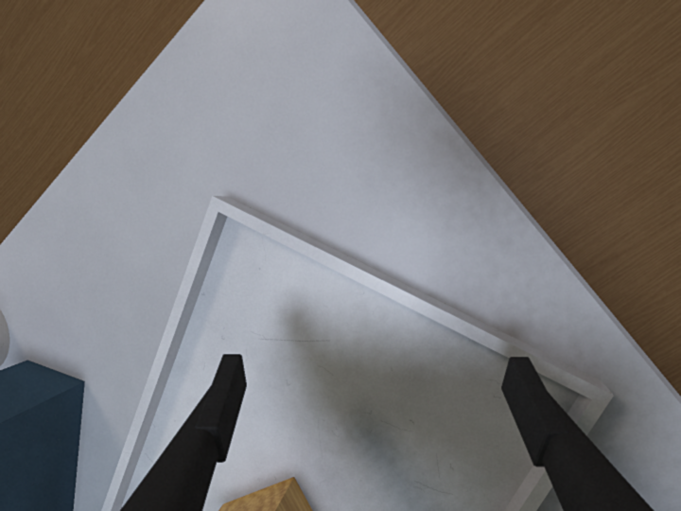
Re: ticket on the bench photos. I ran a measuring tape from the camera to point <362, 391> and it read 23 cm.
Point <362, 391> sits 23 cm from the camera.
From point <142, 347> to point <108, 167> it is 12 cm.
